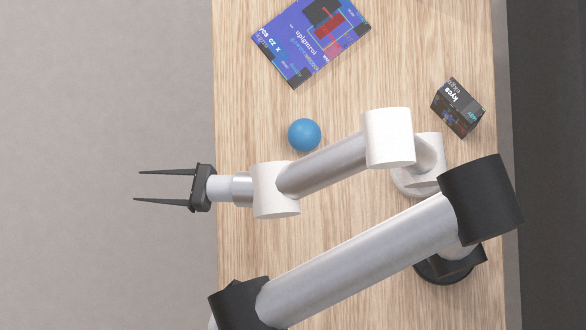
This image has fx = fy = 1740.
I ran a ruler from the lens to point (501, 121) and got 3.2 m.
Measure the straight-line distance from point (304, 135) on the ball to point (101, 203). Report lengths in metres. 0.75 m
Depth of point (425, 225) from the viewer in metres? 1.93 m
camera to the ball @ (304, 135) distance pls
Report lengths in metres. 2.53 m
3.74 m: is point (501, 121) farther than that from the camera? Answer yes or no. no
